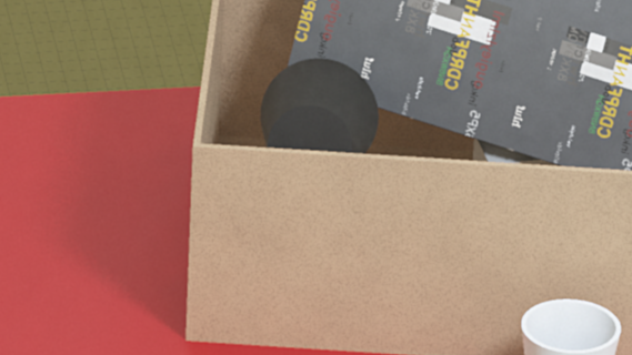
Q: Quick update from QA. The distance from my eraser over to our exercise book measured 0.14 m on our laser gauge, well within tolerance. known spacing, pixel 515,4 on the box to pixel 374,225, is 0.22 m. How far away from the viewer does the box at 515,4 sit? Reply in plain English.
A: Depth: 5.26 m.
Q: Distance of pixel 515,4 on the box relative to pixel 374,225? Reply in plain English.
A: 0.22 m
